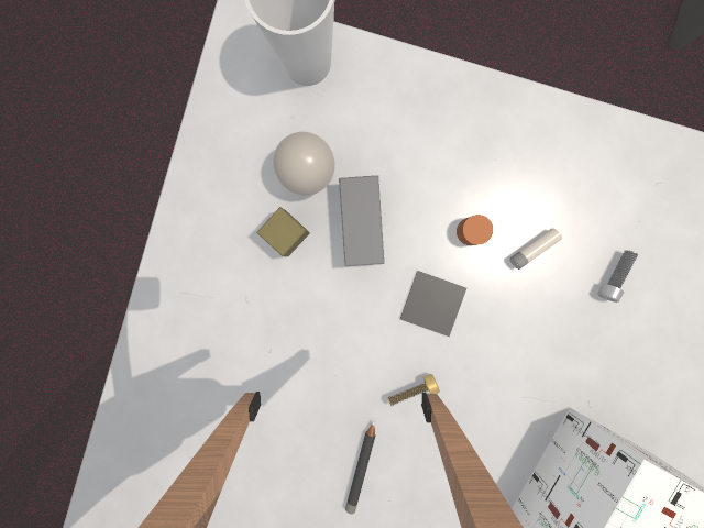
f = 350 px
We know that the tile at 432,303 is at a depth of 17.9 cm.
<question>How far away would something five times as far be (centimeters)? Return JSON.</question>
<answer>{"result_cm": 89.5}</answer>
